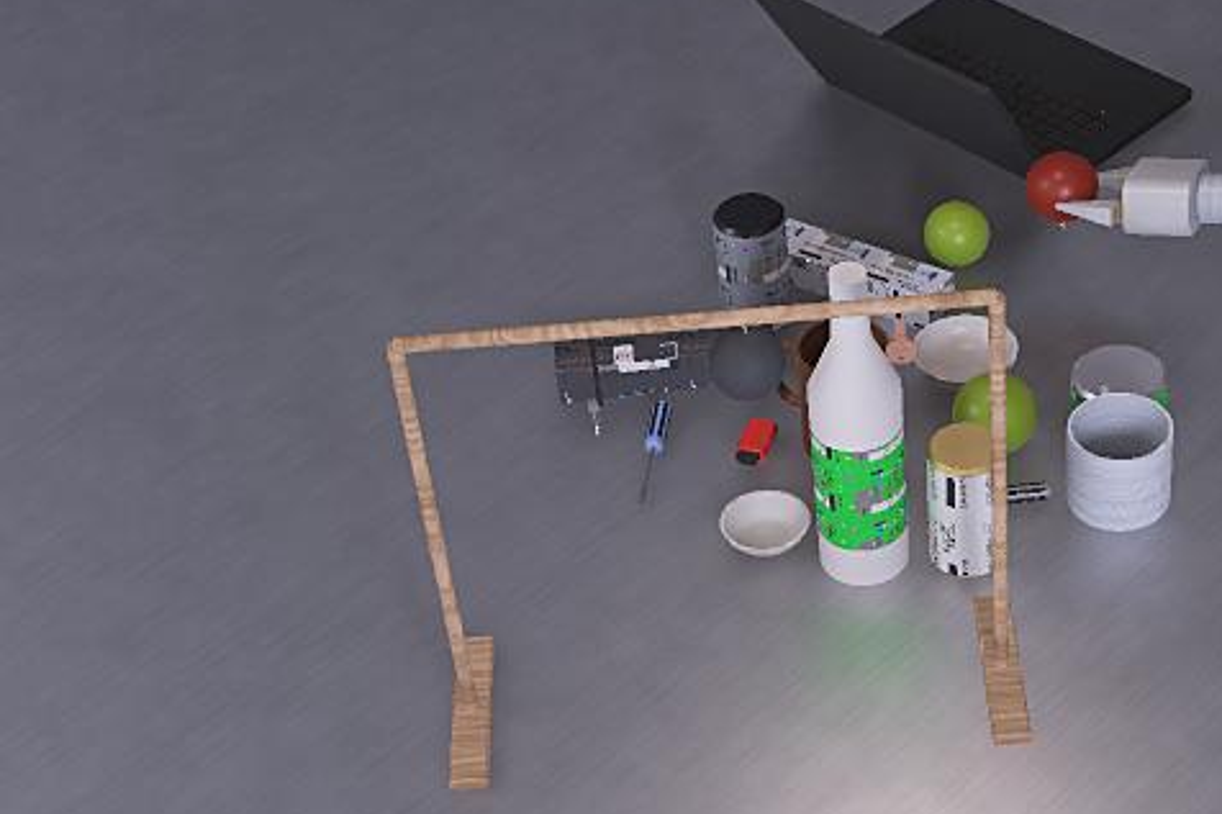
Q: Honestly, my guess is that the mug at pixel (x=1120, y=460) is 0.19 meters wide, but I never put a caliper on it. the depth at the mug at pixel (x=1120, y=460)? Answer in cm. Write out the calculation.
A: True size ≈ 8.6 cm
Opposite edges: (1069, 458), (1171, 458)
Size in the image = 1171 − 1069 = 102 px
Focal length ≈ 2680 px
Depth = focal length × true size ÷ size in the image = 2680 × 8.6 ÷ 102 = 226.0 cm
